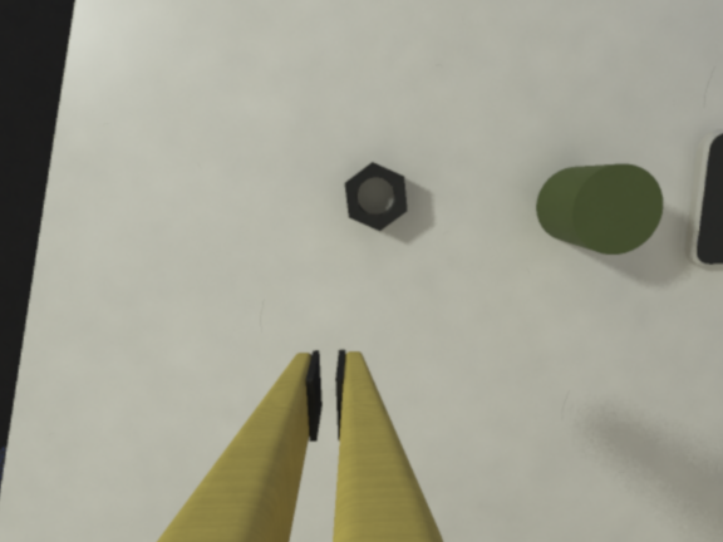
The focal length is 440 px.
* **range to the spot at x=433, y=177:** 9.8 in
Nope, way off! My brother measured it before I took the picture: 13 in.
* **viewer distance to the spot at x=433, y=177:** 13 in
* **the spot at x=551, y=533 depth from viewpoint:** 15.5 in
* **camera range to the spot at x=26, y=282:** 31 in
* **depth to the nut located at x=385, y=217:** 12.4 in
